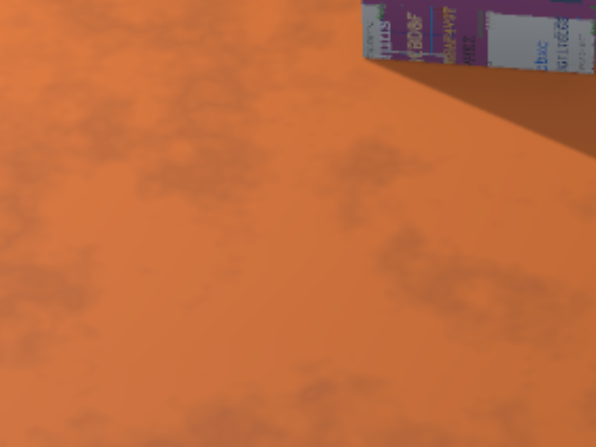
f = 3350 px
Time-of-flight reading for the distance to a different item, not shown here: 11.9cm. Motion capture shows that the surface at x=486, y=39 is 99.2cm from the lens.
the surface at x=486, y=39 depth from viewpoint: 99.2cm
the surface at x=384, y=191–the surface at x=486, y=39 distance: 6.5cm
